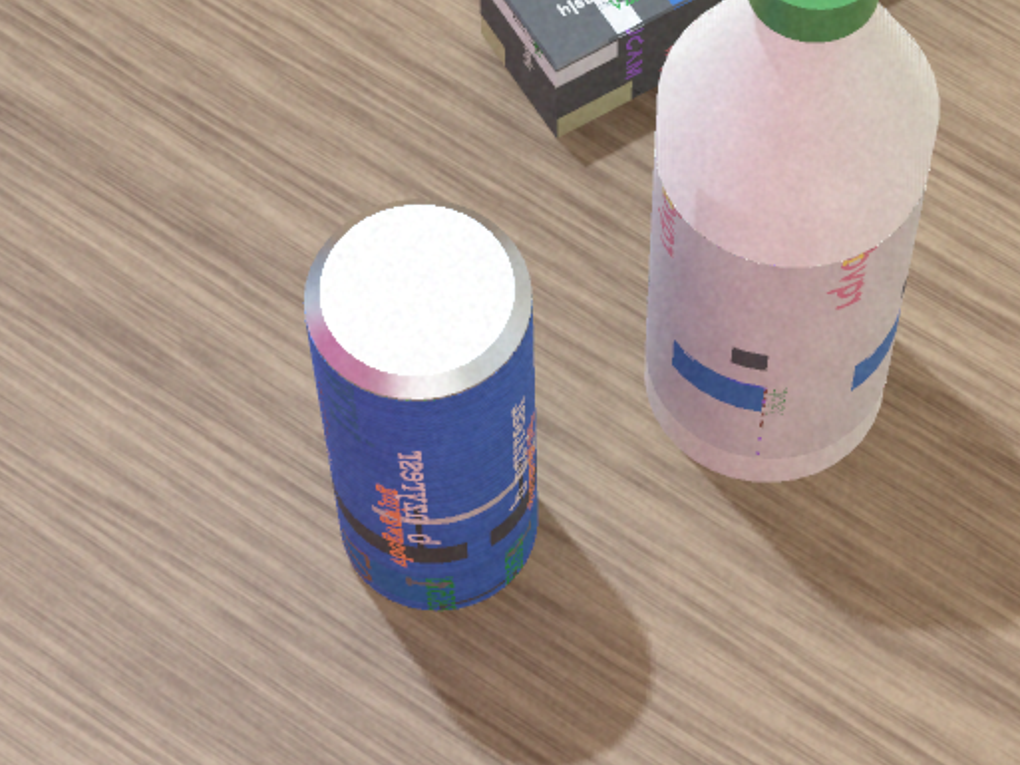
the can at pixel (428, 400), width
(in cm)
5.1
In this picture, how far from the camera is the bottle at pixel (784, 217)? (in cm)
70.1
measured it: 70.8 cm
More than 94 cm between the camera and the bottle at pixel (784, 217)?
No.
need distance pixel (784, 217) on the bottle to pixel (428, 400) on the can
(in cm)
9.3
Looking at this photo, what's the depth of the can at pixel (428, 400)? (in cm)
70.1
